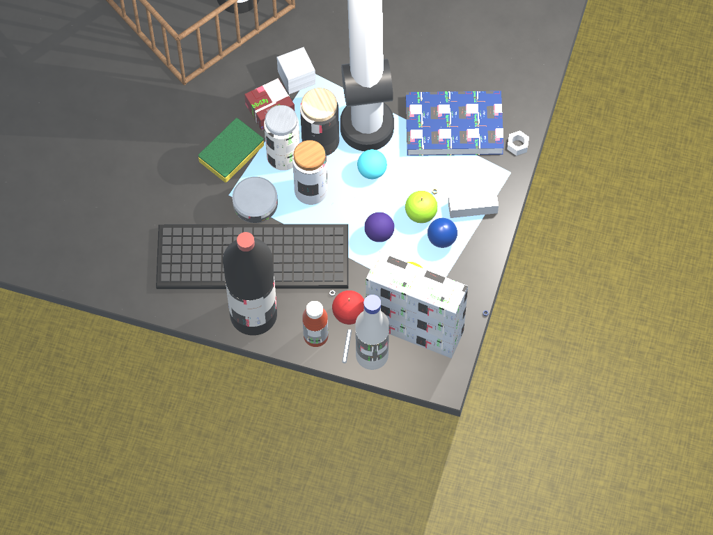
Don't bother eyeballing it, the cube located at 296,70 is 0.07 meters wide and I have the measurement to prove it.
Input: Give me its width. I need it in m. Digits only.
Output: 0.07
